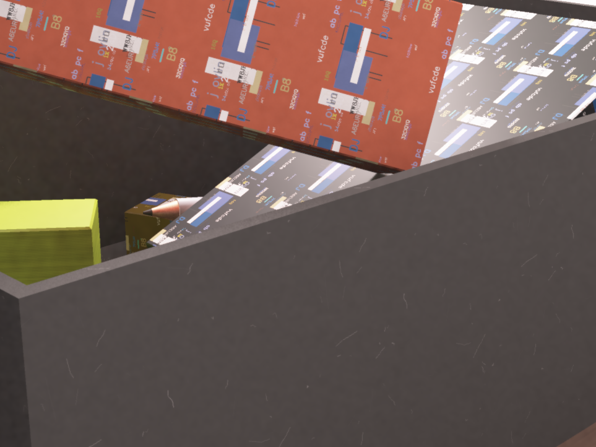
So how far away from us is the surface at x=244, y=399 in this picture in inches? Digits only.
16.7
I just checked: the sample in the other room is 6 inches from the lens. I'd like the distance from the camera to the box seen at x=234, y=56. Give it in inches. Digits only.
20.8
